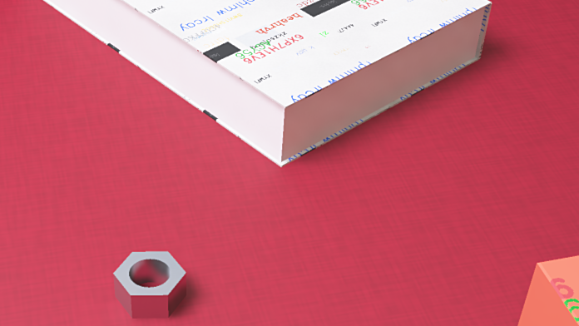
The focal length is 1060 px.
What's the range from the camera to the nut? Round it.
45 cm
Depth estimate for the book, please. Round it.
55 cm
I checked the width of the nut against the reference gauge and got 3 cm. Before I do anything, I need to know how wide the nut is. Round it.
3 cm
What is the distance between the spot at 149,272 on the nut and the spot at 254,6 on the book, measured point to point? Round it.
18 cm
